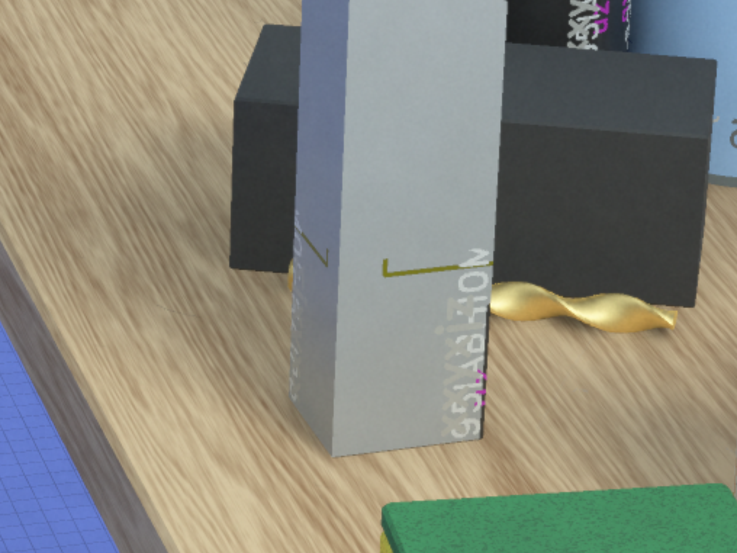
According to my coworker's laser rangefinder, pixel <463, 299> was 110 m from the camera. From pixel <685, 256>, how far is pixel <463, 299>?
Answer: 11.4 cm
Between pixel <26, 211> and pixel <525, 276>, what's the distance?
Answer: 15.2 cm
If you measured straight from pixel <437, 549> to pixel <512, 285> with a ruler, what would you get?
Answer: 20.7 cm
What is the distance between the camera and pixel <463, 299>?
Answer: 110 m can't be right. It looks like about 109.4 cm.
